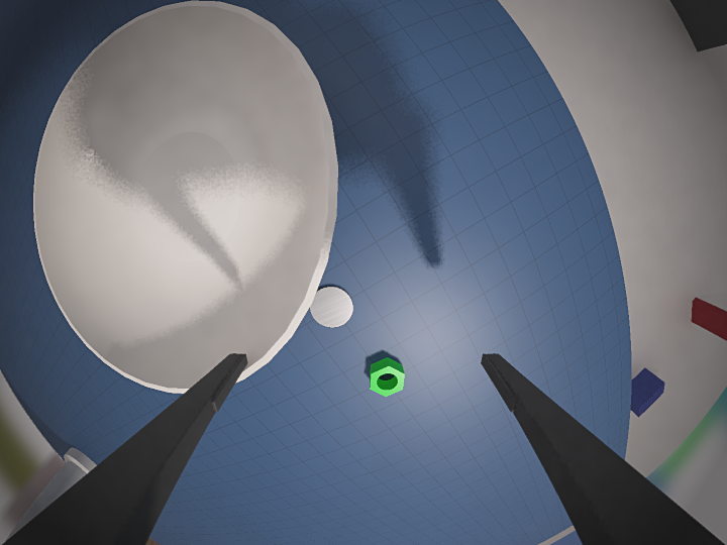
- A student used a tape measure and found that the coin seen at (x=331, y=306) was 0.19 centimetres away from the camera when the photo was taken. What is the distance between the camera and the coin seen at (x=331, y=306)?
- About 15.8 centimetres, going by the photo. Is 0.19 centimetres a typo?
